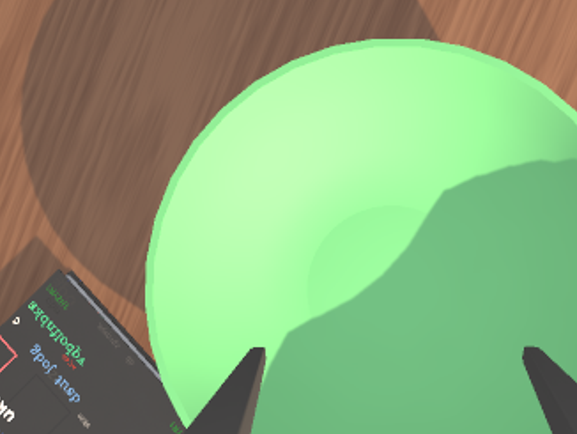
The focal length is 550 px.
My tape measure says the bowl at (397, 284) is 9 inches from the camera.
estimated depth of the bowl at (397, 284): 9 inches
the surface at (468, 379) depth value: 8 inches
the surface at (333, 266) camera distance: 9 inches
